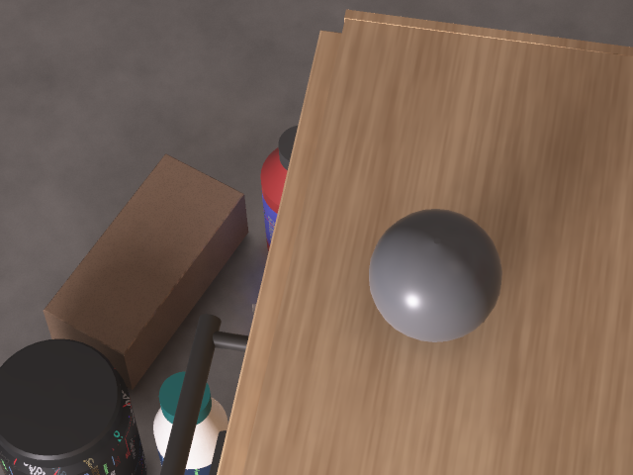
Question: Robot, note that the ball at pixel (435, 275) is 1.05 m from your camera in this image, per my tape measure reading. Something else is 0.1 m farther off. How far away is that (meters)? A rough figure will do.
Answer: 1.15 m

